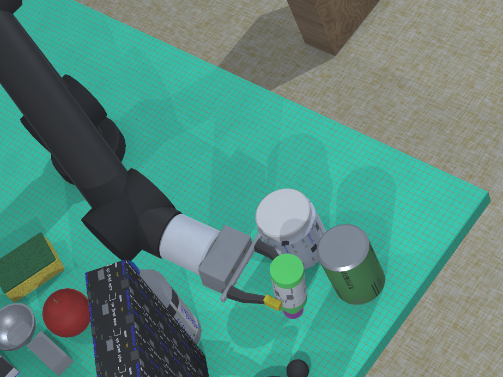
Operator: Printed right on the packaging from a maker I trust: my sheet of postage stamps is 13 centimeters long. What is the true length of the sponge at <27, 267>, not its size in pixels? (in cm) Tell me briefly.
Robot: The span of the sponge at <27, 267> along its longest direction is 10 centimeters.
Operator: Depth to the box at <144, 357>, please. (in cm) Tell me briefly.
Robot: The z-distance from the camera to the box at <144, 357> is 140 centimeters.
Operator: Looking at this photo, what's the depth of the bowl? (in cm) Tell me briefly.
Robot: The range from the camera to the bowl is 184 centimeters.
